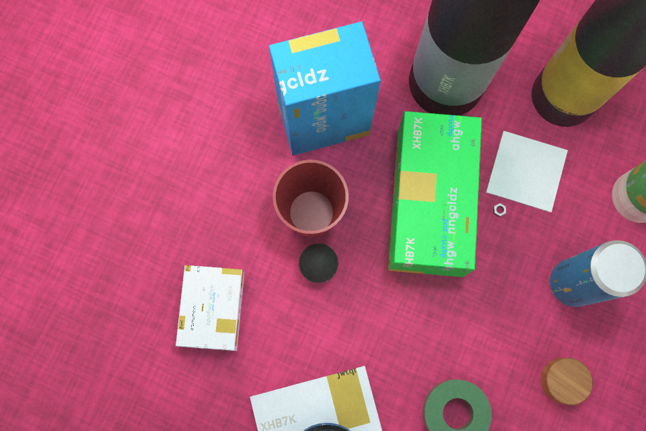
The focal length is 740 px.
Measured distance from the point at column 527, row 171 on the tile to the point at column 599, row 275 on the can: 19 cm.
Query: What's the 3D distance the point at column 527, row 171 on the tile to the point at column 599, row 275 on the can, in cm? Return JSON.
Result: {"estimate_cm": 19}
